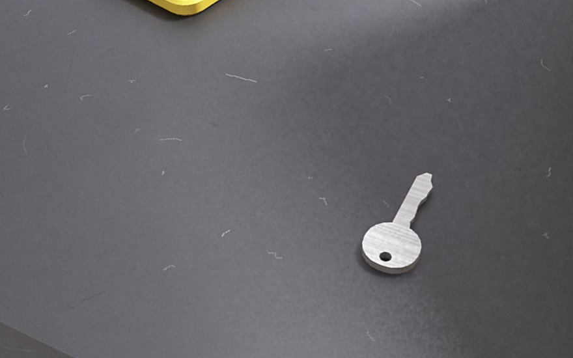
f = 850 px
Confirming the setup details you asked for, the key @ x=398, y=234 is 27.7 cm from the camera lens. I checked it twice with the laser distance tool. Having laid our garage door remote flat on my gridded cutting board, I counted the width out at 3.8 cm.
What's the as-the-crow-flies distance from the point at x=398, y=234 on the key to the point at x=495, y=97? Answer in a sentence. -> Measured in 3D, the distance from the point at x=398, y=234 on the key to the point at x=495, y=97 is 8.3 cm.
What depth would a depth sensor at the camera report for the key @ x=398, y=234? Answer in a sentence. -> The distance from the camera to the key @ x=398, y=234 is 27.7 cm.
